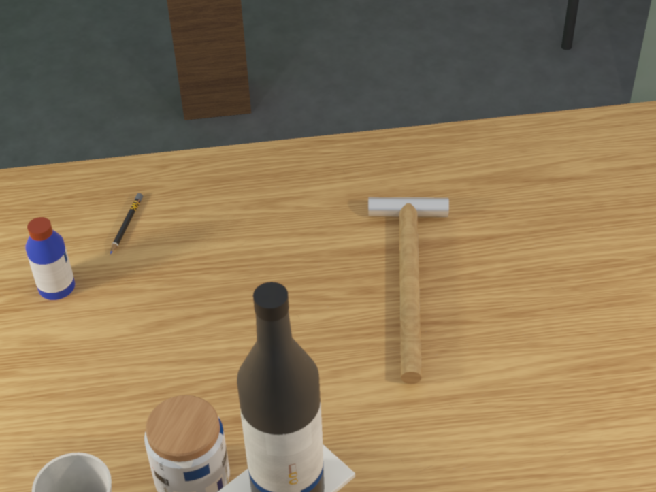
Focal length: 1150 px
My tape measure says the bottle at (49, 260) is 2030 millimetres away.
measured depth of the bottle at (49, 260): 2030 millimetres
